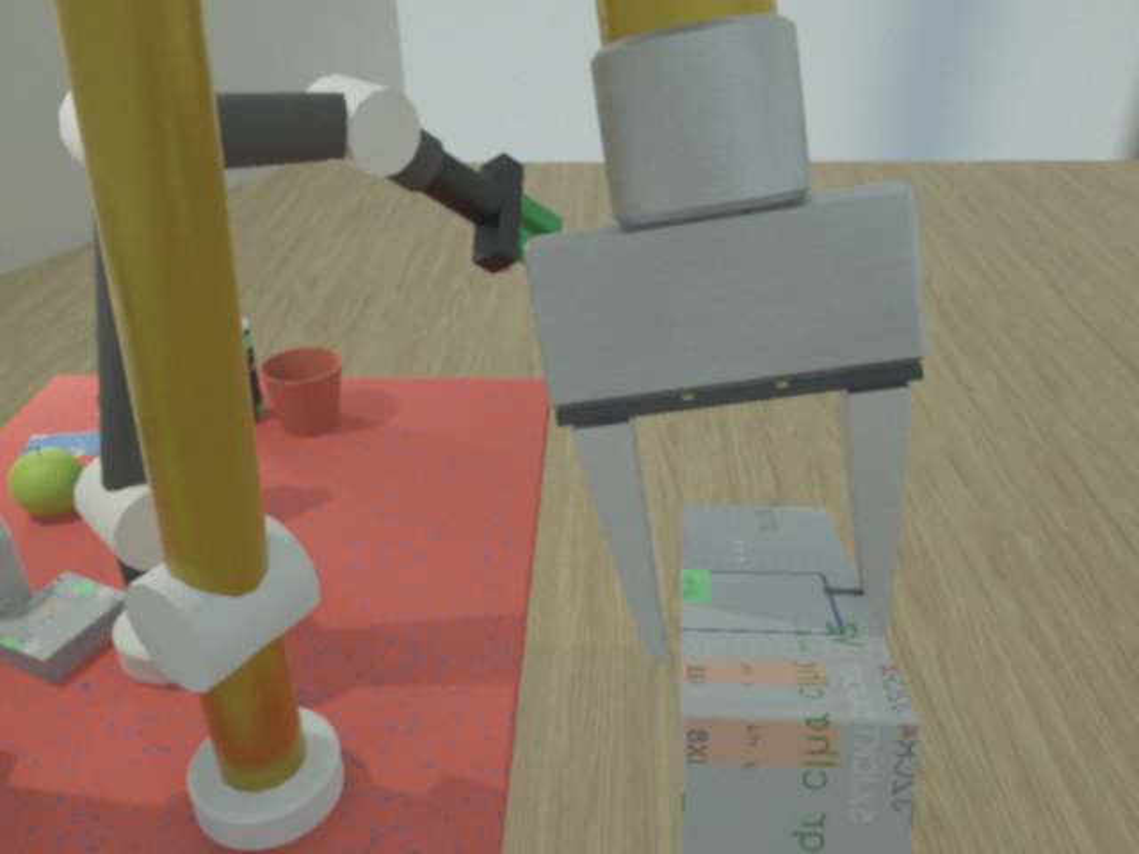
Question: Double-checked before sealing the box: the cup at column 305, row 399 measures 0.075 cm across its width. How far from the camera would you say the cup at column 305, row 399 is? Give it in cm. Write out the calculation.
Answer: 0.075 cm can't be right, so I'll go by the picture.
True size ≈ 7.5 cm
Edges: (269, 392), (339, 392)
Apparent size = 339 - 269 = 70 px
Focal length ≈ 1000 px
Depth = focal length * true size / apparent size = 1000 * 7.5 / 70 = 107.1 cm
